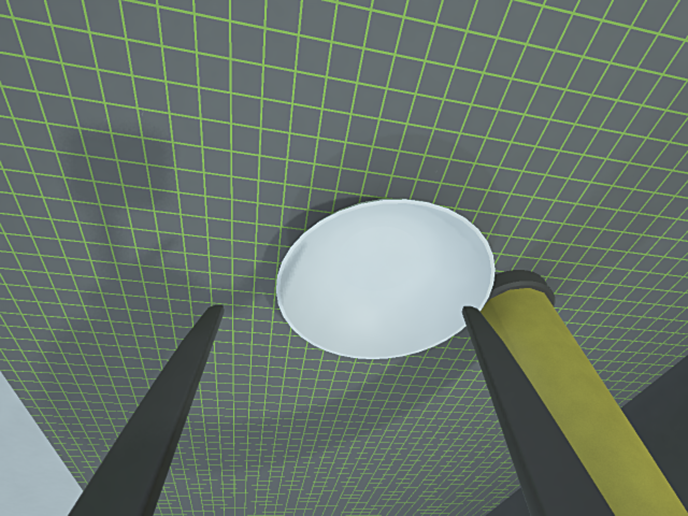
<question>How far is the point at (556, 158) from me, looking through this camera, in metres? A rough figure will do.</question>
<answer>Roughly 0.3 meters from the viewpoint.</answer>
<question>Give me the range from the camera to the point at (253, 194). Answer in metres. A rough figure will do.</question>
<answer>Roughly 0.3 meters from the viewpoint.</answer>
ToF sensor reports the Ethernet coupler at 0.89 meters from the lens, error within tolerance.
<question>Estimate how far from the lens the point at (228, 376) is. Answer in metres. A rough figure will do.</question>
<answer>I'd estimate 0.47 meters.</answer>
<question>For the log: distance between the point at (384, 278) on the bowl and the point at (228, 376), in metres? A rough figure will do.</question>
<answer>They're about 0.25 meters apart.</answer>
